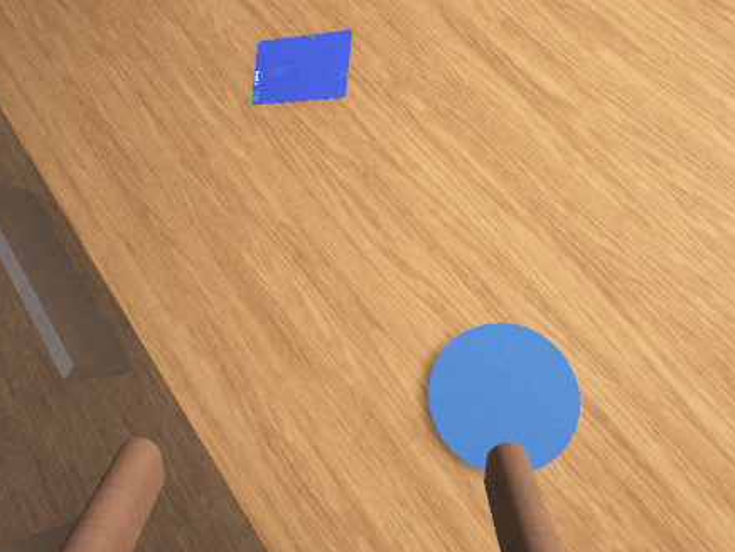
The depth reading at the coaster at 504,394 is 353 millimetres.
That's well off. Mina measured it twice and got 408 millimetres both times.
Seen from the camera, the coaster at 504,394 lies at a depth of 408 millimetres.
